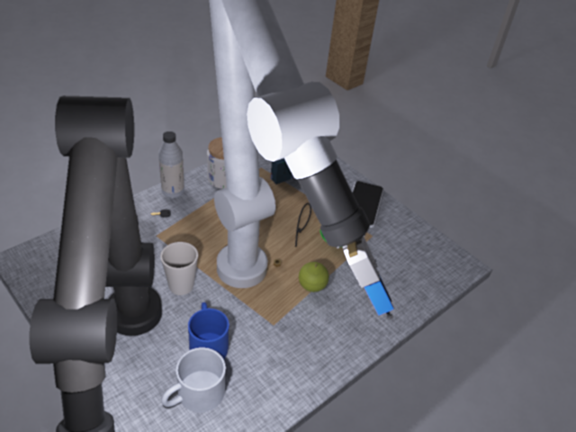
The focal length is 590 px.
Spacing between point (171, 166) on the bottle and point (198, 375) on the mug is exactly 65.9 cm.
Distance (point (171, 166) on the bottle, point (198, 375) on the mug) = 65.9 cm
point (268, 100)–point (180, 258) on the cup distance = 75.5 cm
